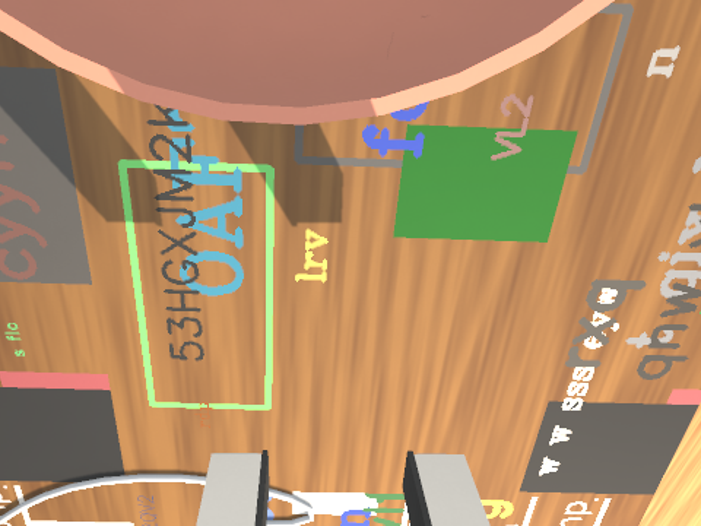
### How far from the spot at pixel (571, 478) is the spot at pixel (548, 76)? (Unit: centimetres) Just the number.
17.4

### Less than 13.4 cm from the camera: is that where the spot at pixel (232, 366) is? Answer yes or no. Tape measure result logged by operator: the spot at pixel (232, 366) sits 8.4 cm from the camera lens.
yes

